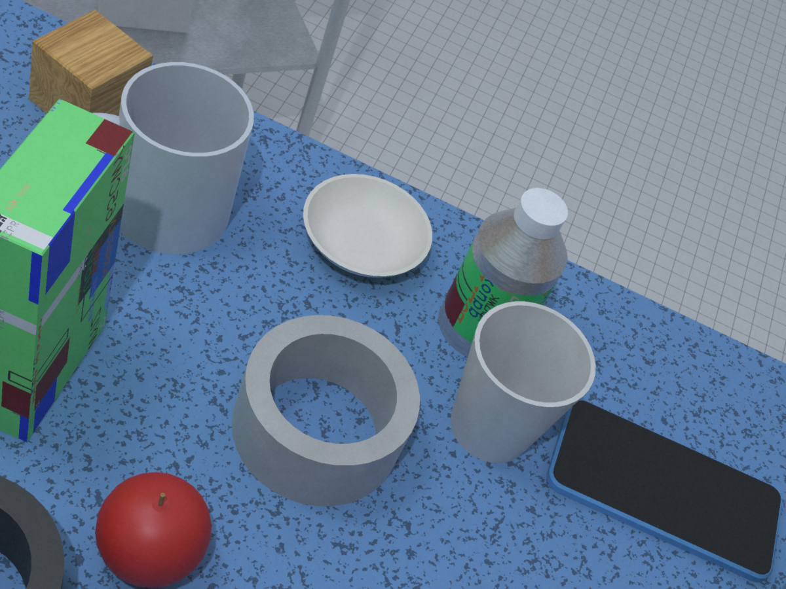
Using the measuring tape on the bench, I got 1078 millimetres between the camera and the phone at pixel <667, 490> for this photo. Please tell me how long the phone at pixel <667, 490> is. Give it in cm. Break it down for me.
Distance ~ 107.8 cm (as stated)
Edges: (557, 440), (777, 539)
Apparent size = sqrt((777 - 557)**2 + (539 - 440)**2) = 241 px
Focal length ~ 1250 px
True size = distance * apparent size / focal length = 107.8 * 241 / 1250 = 20.8 cm
